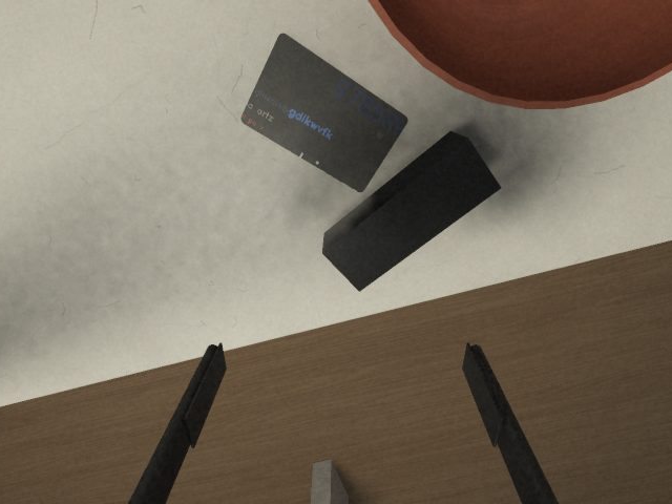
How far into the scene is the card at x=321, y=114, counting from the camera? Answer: 213 mm
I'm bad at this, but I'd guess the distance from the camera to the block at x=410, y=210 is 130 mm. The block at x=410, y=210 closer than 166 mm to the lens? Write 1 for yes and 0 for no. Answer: 0
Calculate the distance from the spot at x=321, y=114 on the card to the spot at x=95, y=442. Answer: 2043 mm
